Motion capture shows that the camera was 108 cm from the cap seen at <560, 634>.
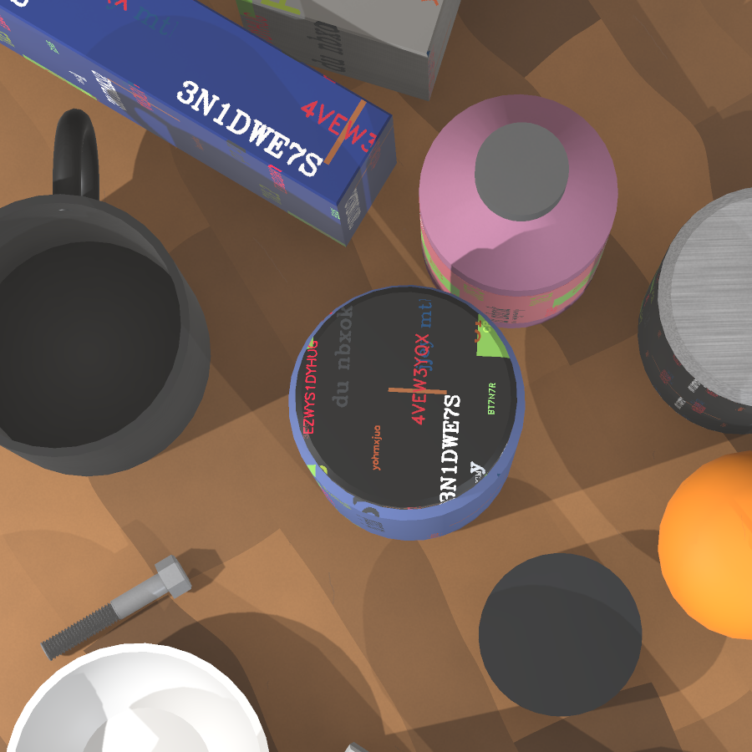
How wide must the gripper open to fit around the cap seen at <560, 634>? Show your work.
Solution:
Depth ~ 108.0 cm (given)
Endpoints: (484, 604), (635, 664)
Apparent size = sqrt((635 - 484)**2 + (664 - 604)**2) = 162 px
Focal length ~ 2950 px
Actual size = depth * apparent size / focal length = 108.0 * 162 / 2950 = 5.9 cm
